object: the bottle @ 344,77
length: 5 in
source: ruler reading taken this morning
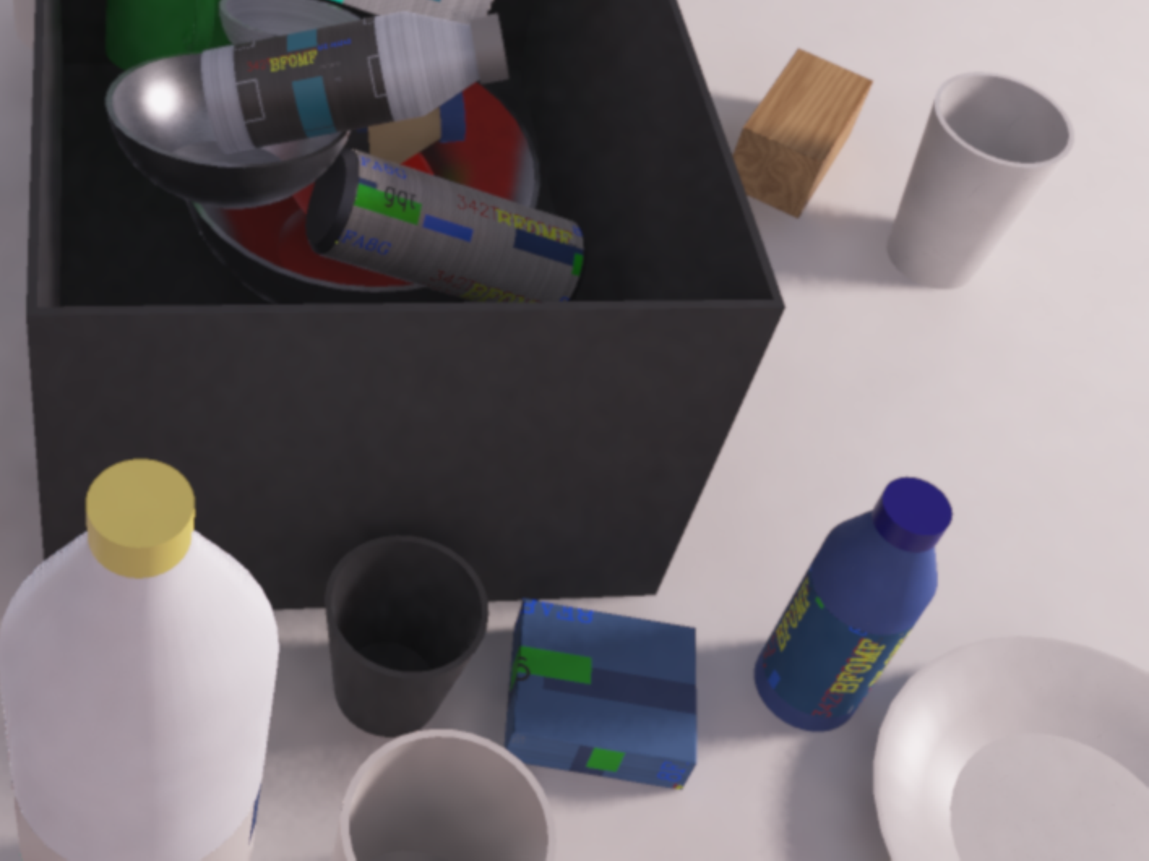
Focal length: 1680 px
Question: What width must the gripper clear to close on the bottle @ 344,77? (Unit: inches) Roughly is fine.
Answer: 2 in

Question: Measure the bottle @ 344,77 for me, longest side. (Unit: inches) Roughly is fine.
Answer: 5 in.

